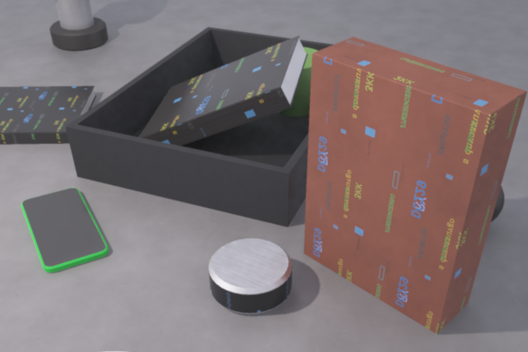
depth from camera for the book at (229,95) Approximately 77.5 centimetres.
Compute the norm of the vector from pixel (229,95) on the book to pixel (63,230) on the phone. Approximately 27.1 centimetres.
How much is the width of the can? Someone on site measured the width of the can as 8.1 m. I think there's been a mix-up: it looks like 8.1 centimetres, not 8.1 m.
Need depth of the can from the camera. Approximately 58.2 centimetres.
